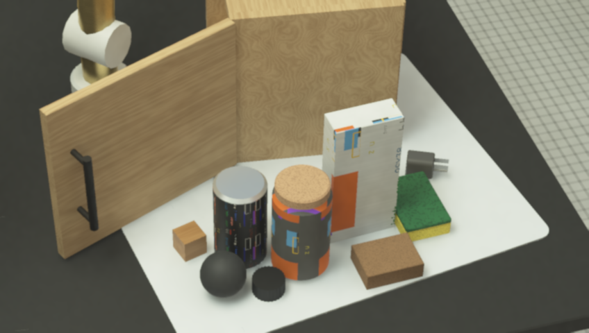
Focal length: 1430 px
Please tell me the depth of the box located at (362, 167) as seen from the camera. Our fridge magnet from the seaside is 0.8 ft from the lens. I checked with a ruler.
Approximately 5.7 ft.

